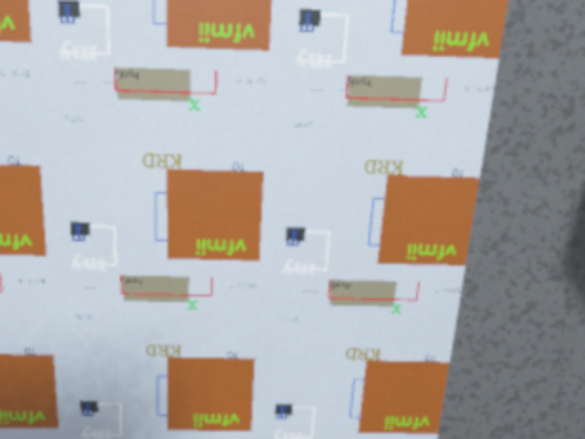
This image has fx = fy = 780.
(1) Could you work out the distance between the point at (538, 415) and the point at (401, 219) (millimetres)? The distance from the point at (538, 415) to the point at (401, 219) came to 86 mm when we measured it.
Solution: 86
